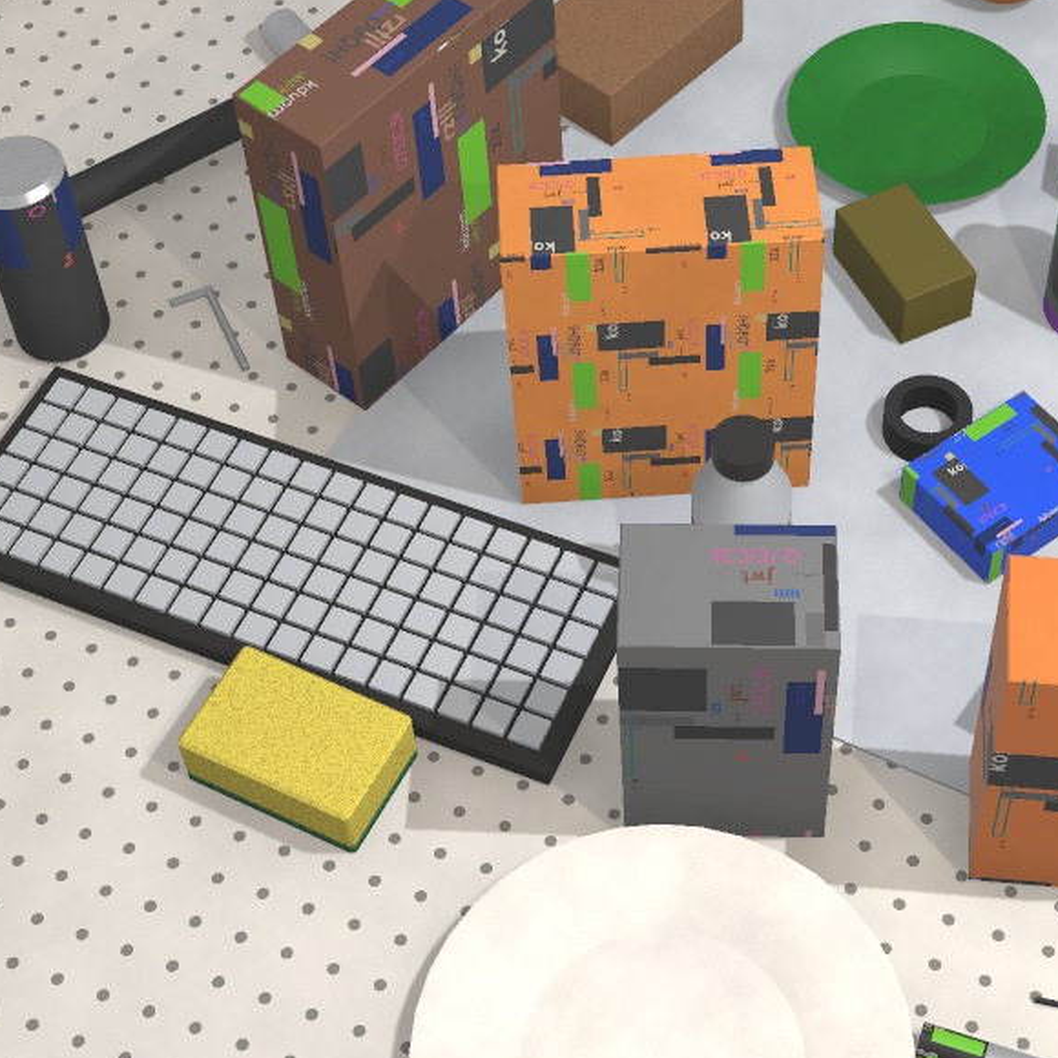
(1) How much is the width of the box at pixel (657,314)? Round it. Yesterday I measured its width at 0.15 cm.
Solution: 0.15 cm can't be right. It looks like about 0.15 meters.
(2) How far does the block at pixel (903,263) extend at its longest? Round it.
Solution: 0.09 meters
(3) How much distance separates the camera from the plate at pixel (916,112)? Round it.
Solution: 1.43 meters
